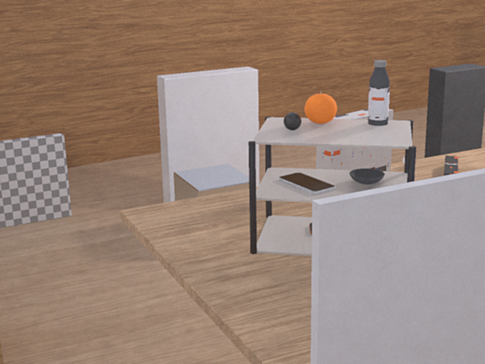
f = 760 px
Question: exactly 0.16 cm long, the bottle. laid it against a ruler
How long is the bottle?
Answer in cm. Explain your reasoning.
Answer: 0.16 cm can't be right, so I'll go by the picture.
Depth: about 188.5 cm
Edge pixels: (378, 60), (378, 125)
Size in the image = 125 - 60 = 65 px
True size = depth * size in the image / focal length = 188.5 * 65 / 760 = 16.1 cm
